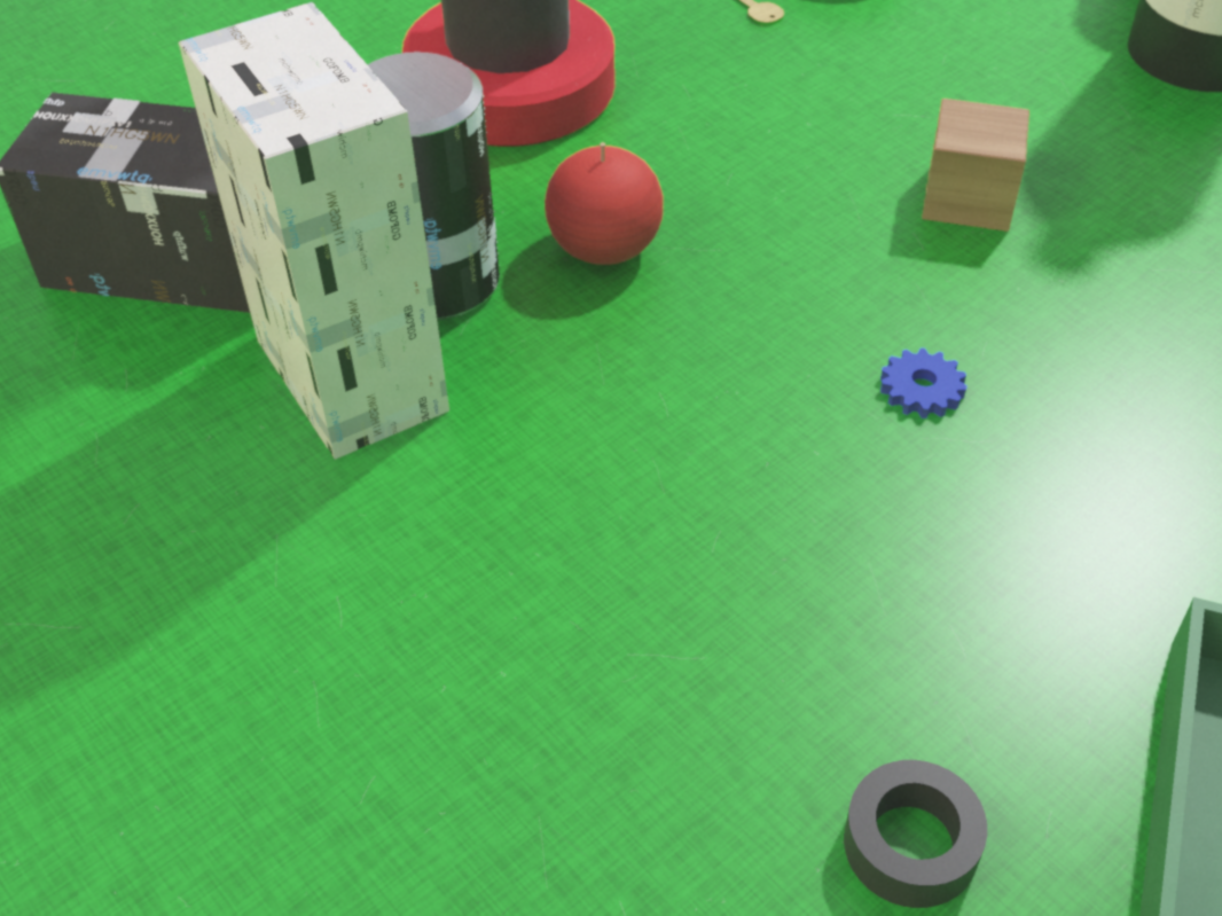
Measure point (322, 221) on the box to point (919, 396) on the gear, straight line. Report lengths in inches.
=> Approx. 11.7 inches
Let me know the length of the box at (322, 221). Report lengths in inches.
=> Approx. 7.7 inches
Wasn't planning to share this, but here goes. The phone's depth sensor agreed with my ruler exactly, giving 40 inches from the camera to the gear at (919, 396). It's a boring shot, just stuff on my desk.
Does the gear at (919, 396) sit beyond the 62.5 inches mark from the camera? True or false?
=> False
